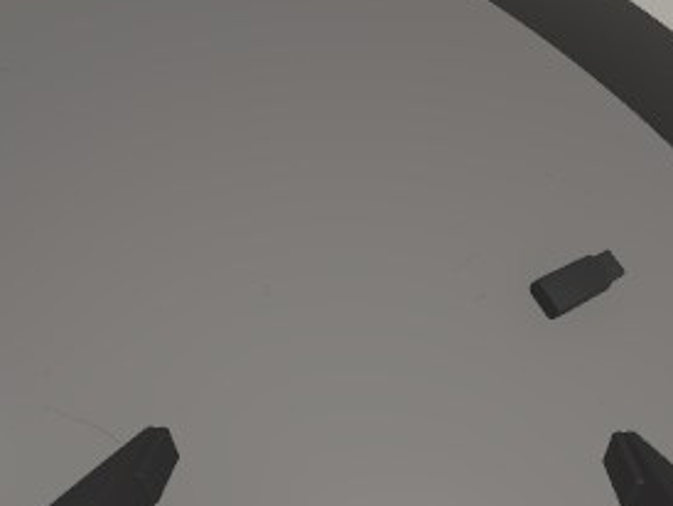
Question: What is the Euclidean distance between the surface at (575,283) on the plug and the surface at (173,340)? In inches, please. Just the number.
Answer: 5.4

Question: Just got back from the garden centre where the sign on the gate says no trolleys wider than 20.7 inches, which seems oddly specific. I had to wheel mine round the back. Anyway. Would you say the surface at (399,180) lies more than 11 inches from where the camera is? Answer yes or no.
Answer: no

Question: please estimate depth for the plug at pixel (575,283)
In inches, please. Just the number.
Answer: 6

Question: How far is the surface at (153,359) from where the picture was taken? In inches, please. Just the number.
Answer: 5.2

